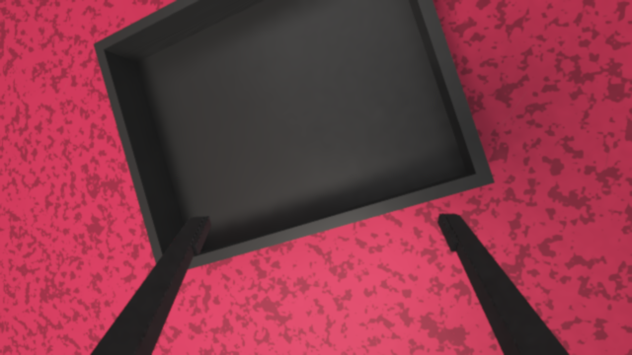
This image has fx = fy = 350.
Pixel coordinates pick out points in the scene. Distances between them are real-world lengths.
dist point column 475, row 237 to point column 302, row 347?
17.6 cm
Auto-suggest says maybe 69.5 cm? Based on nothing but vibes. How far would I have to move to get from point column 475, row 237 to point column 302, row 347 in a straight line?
17.6 cm
